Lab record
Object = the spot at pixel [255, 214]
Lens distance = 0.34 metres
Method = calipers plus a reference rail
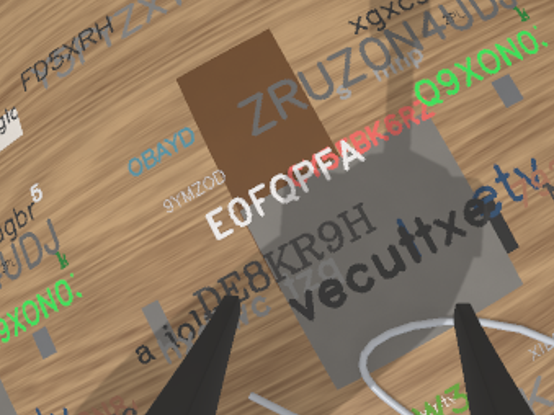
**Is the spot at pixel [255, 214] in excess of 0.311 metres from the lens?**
yes

